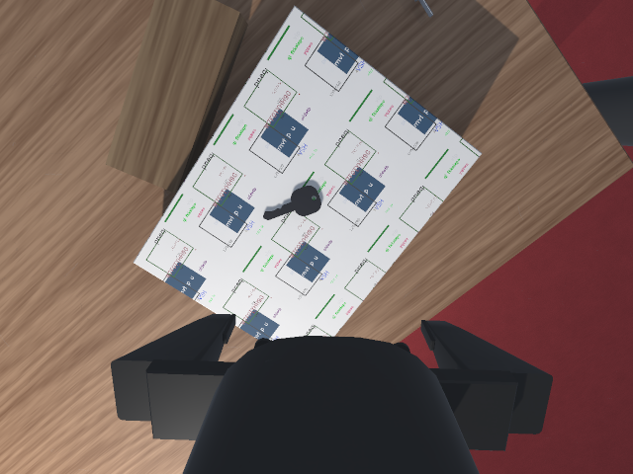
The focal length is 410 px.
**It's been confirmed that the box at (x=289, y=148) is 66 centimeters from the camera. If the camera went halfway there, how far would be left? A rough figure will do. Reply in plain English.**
That would be 33 centimeters.

